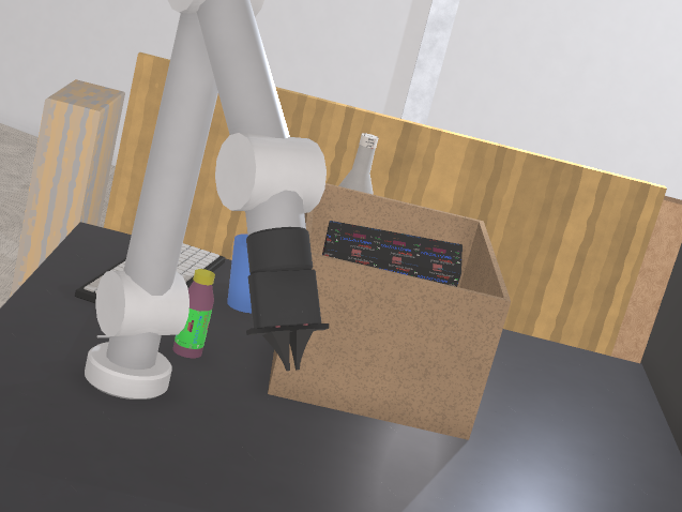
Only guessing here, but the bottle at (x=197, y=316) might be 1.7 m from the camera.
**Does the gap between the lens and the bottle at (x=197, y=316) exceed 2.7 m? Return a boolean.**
False

